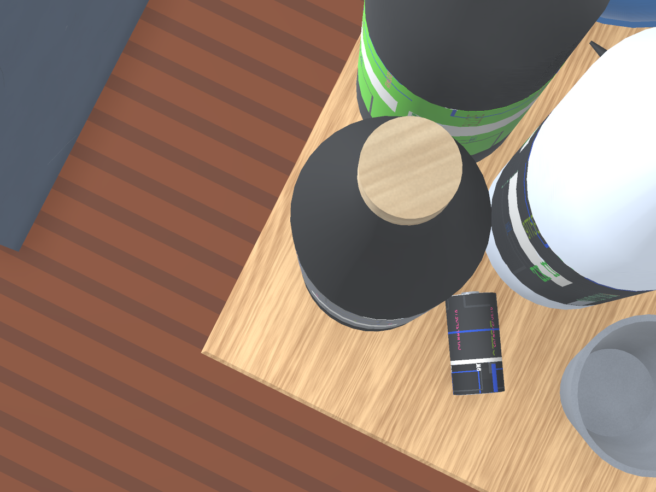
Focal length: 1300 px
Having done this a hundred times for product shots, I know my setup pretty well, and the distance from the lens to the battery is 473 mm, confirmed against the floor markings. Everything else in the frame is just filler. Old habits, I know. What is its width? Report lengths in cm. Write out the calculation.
Distance from the camera ≈ 47.3 cm (from the question)
Edge pixels: (448, 345), (500, 340)
Span in pixels = √((500 - 448)² + (345 - 340)²) = 52 px
Physical span = distance from the camera · span in pixels / focal length = 47.3 · 52 / 1300 = 1.9 cm
